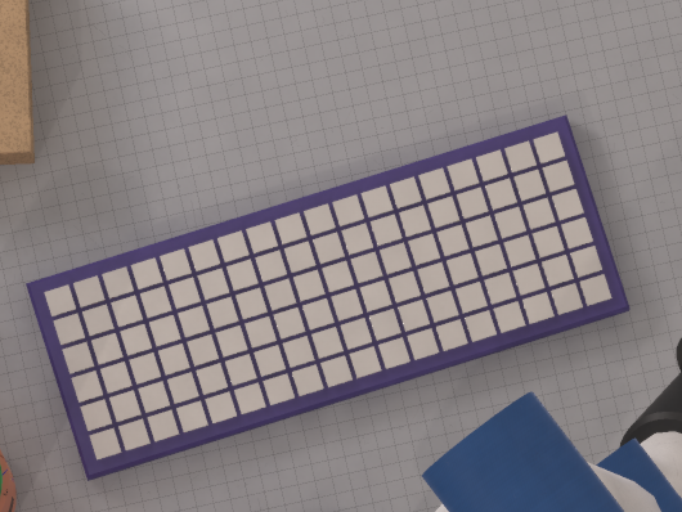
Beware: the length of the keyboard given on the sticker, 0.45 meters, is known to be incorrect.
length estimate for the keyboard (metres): 0.36
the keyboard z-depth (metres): 2.86
